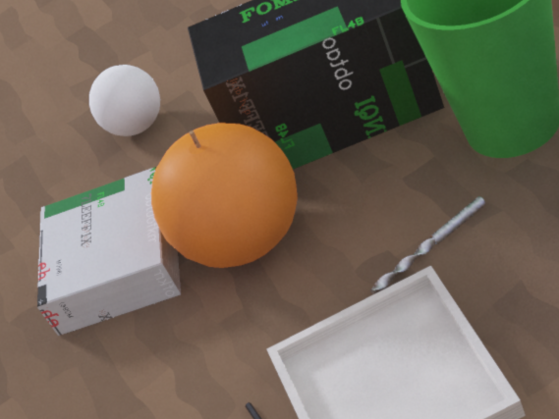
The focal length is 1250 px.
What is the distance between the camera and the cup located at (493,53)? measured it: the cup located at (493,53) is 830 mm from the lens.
830 mm
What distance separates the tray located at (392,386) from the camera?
Approx. 789 mm
